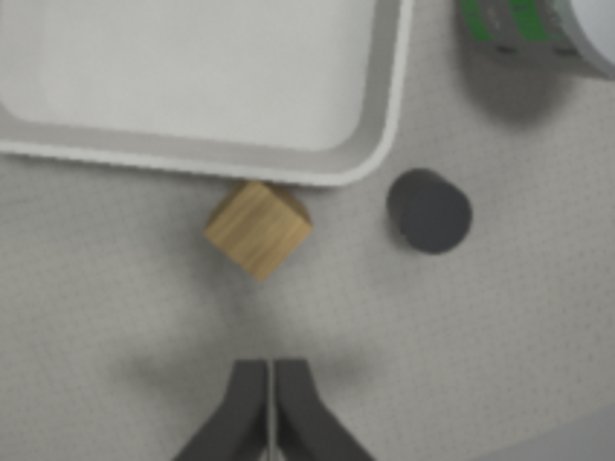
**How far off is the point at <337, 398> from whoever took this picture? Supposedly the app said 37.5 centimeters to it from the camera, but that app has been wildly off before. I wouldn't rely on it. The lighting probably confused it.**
Close to 33 centimeters.

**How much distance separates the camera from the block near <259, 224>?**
It's 25.6 centimeters away.

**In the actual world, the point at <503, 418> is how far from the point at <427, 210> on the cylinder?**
roughly 17.3 centimeters

